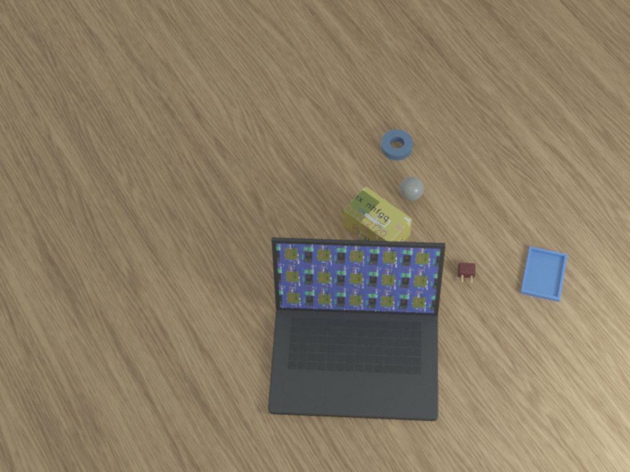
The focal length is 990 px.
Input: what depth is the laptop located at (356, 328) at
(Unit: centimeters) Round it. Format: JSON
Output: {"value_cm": 200}
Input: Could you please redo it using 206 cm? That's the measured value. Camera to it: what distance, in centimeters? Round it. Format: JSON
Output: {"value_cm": 206}
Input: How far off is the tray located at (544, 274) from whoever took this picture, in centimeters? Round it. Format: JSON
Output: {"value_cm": 212}
